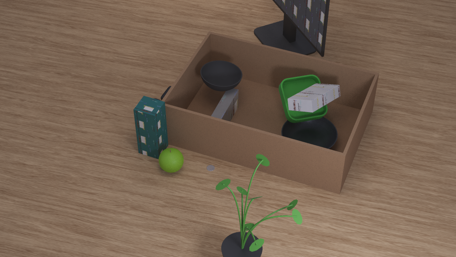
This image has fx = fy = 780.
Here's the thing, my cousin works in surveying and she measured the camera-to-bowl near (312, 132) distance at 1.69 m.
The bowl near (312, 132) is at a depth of 1.69 m.
